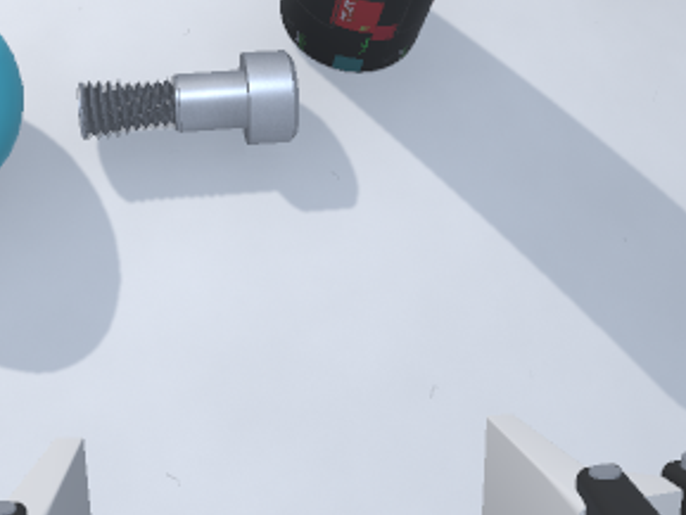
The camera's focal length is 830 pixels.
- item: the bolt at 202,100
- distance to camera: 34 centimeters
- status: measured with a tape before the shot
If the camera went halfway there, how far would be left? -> 17 centimeters
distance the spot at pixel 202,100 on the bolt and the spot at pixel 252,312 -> Roughly 9.1 centimeters
